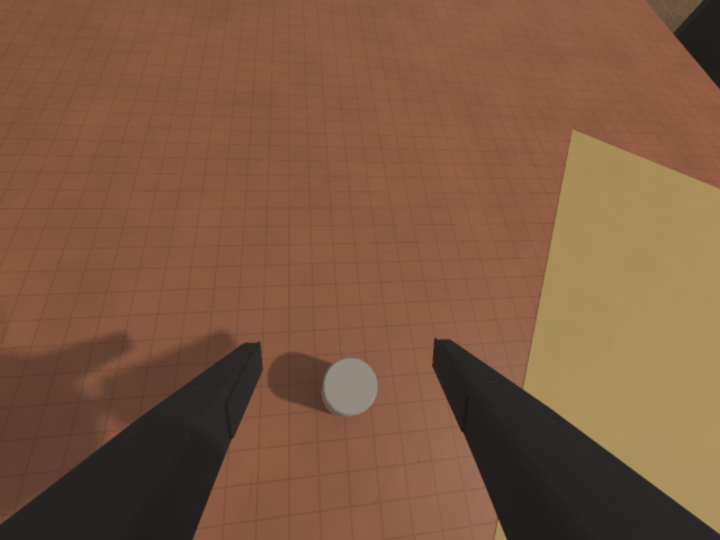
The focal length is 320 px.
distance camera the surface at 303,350 0.234m
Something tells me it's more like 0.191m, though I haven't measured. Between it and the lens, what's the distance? 0.234m
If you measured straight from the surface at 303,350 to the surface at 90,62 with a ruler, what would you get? 0.373m
